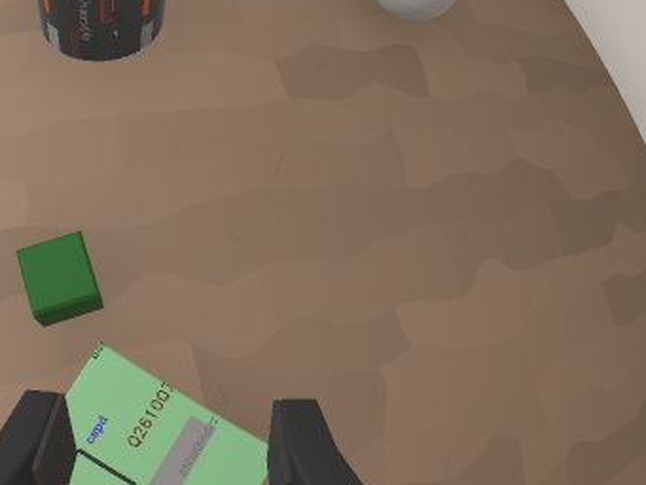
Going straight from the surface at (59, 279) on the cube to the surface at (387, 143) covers 20 cm.
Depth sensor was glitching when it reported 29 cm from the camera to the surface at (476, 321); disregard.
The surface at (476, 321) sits 28 cm from the camera.
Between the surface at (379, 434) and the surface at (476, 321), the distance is 9 cm.
